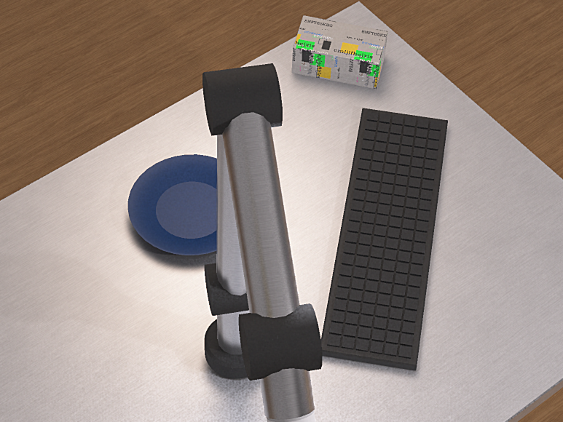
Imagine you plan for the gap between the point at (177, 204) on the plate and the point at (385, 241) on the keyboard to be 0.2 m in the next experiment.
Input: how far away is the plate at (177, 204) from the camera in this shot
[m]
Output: In camera coordinates, the plate at (177, 204) has a depth of 1.94 m.
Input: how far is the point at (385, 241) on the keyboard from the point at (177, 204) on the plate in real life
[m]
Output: Straight-line distance, the point at (177, 204) on the plate to the point at (385, 241) on the keyboard: 0.3 m.
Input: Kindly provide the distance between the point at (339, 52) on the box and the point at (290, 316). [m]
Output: The distance from the point at (339, 52) on the box to the point at (290, 316) is 0.84 m.
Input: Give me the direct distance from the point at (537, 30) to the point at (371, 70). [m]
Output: The vector from the point at (537, 30) to the point at (371, 70) has a length of 1.28 m.
